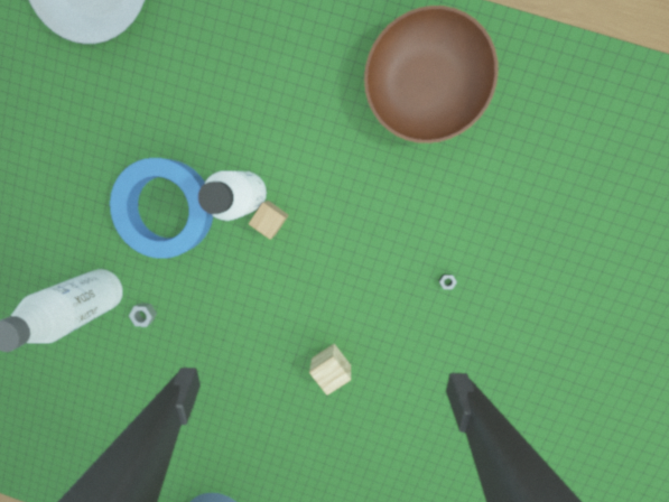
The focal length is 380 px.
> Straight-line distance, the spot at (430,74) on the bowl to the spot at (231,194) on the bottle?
24.9 centimeters
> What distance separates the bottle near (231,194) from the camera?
33.2 centimeters
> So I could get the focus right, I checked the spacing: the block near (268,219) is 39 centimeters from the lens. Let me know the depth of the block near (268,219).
39 centimeters
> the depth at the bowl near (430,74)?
38.1 centimeters
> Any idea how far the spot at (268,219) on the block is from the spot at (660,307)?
42.5 centimeters
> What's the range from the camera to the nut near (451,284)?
42.3 centimeters
